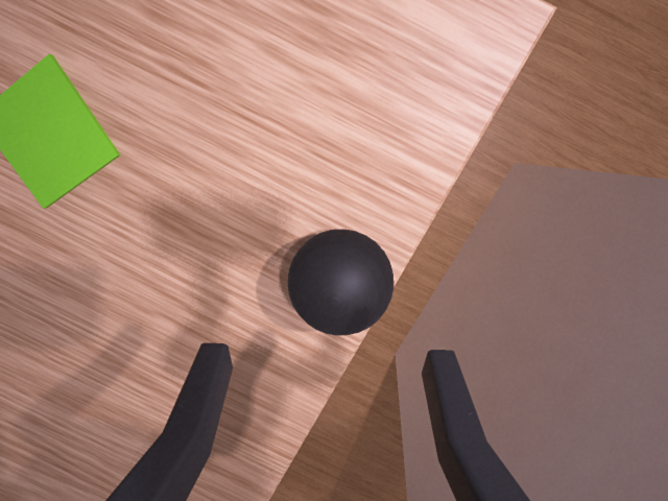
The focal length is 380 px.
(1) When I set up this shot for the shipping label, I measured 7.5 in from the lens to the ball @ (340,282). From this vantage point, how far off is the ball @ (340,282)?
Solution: 7.5 in
